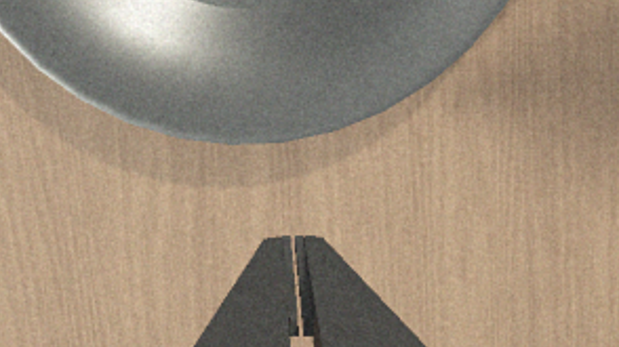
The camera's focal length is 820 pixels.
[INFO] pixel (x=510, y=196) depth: 10.4 inches
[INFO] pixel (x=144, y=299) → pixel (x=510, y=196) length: 4.8 inches
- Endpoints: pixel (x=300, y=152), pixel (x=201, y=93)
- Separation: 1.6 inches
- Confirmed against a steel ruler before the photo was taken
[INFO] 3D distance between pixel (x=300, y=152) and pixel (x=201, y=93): 1.6 inches
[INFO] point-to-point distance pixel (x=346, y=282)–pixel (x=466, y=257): 5.6 inches
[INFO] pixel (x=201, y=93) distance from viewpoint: 9.3 inches
